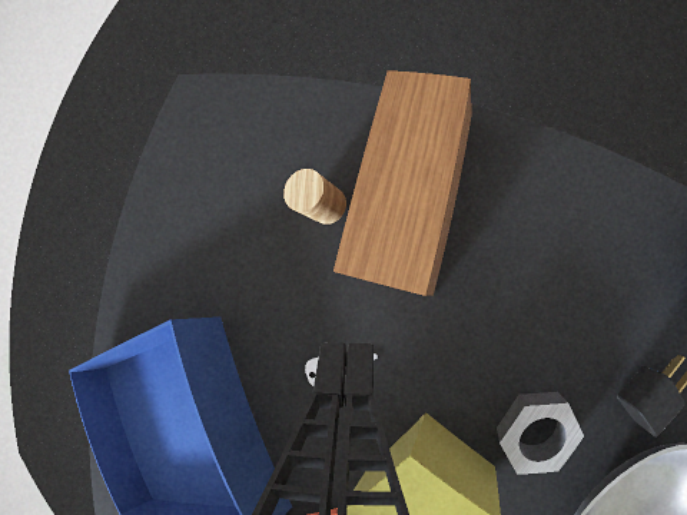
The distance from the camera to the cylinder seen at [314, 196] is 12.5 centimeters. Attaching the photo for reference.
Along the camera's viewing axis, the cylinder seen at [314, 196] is 12.5 centimeters out.
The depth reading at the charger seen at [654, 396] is 7.4 centimeters.
